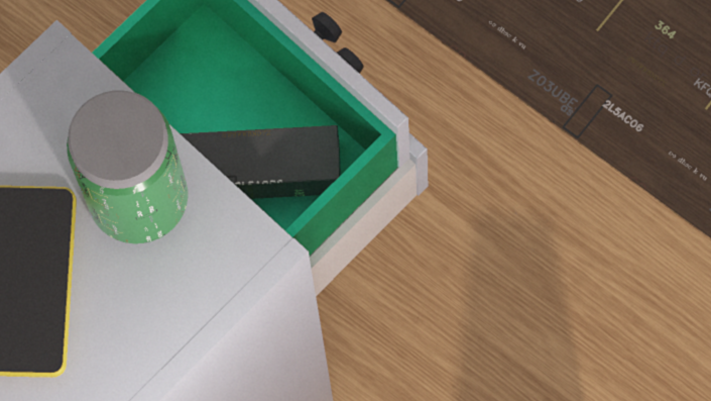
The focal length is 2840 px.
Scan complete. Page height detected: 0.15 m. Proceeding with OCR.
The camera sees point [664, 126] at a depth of 3.48 m.
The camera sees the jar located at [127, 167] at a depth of 2.04 m.
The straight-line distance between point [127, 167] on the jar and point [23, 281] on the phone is 0.17 m.
